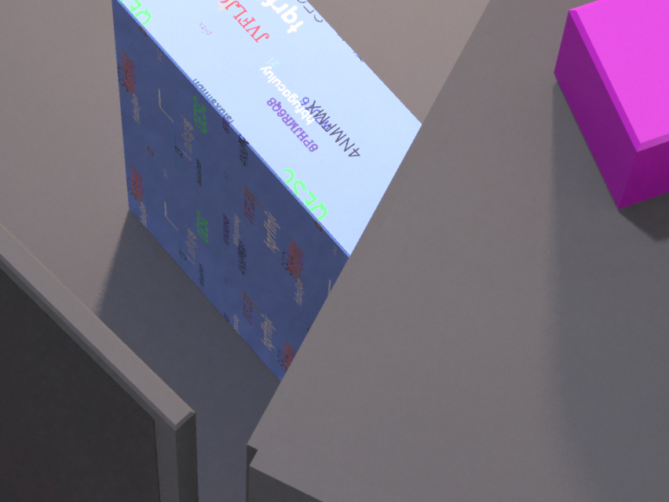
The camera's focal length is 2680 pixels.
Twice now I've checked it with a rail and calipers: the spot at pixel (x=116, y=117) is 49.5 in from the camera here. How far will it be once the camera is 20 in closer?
29.5 in.
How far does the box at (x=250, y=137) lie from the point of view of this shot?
Approximately 40.5 in.
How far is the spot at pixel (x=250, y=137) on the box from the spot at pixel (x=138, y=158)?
Approximately 5.9 in.
